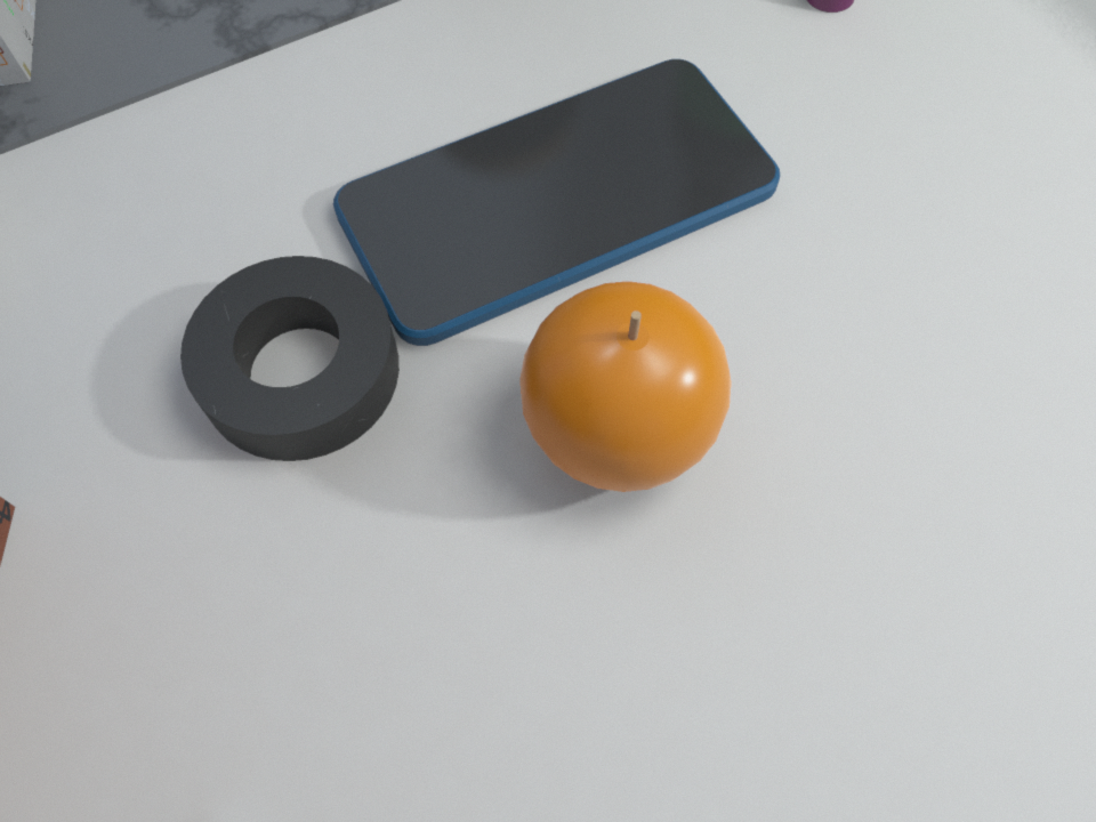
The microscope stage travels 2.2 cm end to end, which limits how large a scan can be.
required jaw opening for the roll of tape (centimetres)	6.1
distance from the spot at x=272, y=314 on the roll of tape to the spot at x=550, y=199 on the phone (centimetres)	10.1
